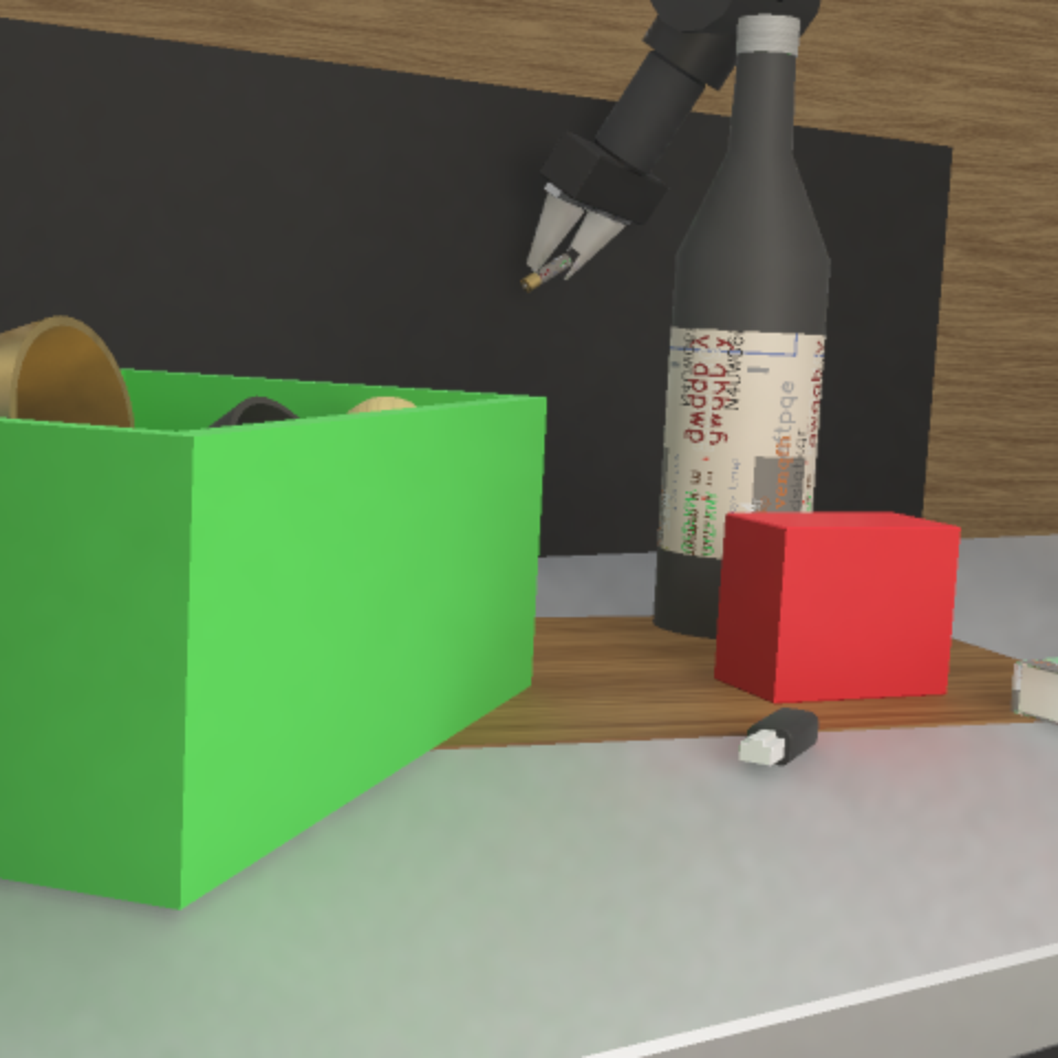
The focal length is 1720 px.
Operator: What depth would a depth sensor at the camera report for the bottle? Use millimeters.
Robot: About 823 mm.
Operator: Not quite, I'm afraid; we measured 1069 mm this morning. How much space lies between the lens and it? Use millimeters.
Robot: 1069 mm.
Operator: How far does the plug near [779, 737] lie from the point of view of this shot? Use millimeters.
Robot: About 793 mm.
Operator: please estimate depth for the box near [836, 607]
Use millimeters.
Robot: About 923 mm.
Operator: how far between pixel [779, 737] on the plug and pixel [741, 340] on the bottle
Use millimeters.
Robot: About 349 mm.
